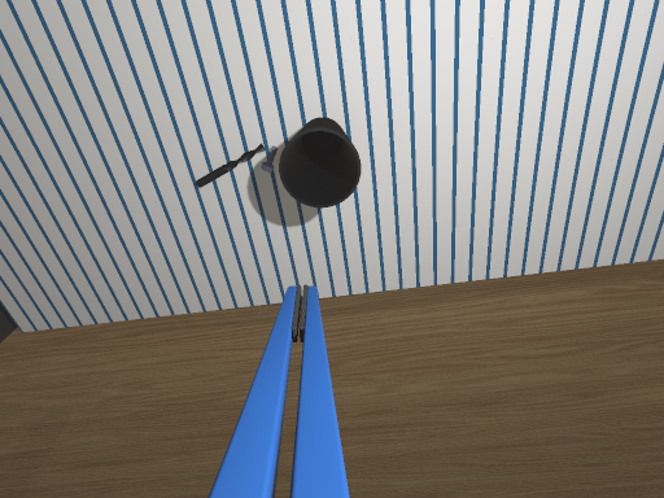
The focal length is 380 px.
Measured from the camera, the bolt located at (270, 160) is 47.5 cm away.
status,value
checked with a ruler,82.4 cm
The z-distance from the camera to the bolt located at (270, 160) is 82.4 cm.
